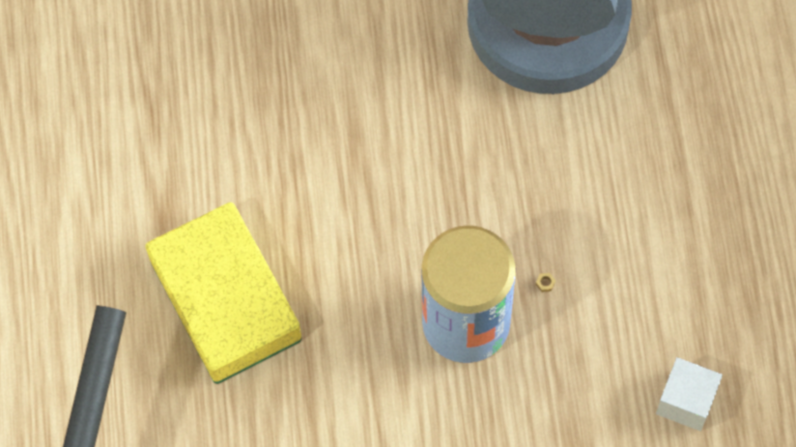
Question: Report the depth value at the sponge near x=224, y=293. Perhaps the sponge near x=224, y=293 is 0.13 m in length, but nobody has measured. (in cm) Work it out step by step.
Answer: Real size ≈ 11.9 cm
Endpoints: (187, 222), (261, 362)
Apparent size = √((261 − 187)² + (362 − 222)²) = 158 px
Focal length ≈ 2190 px
Distance = focal length × real size / apparent size = 2190 × 11.9 / 158 = 164.9 cm
